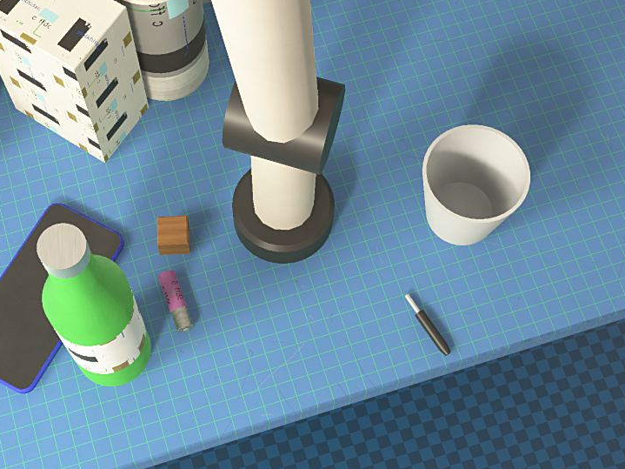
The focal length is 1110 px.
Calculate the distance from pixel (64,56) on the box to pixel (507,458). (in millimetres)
Around 1150 mm, point to point.
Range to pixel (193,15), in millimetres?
That's 881 mm.
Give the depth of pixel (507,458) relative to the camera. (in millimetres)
1734 mm or so.
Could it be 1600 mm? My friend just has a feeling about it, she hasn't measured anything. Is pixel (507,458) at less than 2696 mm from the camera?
Yes.
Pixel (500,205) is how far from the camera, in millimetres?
About 922 mm.
